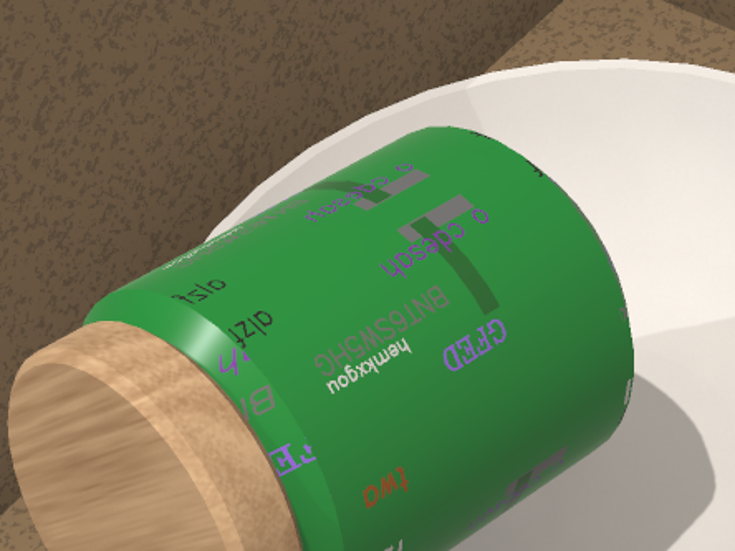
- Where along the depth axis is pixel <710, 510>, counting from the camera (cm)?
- The camera sees pixel <710, 510> at a depth of 48.2 cm.
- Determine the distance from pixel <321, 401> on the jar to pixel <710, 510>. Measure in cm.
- The direct distance between pixel <321, 401> on the jar and pixel <710, 510> works out to 12.4 cm.
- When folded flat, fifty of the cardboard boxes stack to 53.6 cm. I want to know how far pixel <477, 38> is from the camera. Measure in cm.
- The camera depth at pixel <477, 38> is 58.7 cm.
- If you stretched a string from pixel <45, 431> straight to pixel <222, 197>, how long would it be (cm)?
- Measured in 3D, the distance from pixel <45, 431> to pixel <222, 197> is 13.8 cm.
